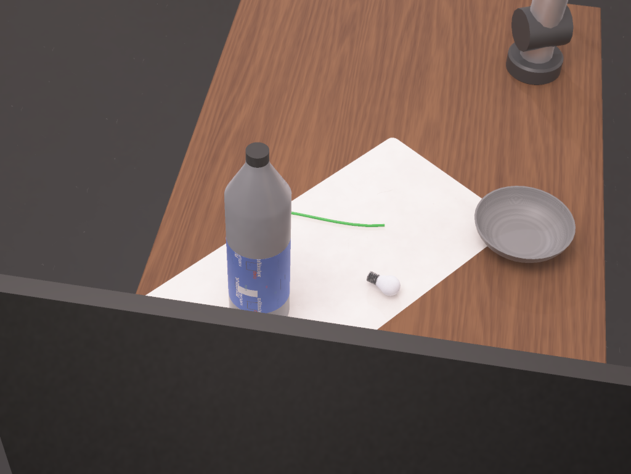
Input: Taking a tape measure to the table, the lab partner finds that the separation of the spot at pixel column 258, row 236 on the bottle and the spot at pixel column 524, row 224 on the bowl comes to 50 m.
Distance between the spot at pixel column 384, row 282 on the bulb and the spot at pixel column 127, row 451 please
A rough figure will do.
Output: 58 centimeters
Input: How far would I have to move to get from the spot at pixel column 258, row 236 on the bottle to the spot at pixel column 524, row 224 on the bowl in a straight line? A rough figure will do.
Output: 50 m can't be right. It looks like about 50 centimeters.
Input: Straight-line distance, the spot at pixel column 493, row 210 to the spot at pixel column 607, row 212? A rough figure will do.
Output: 99 centimeters
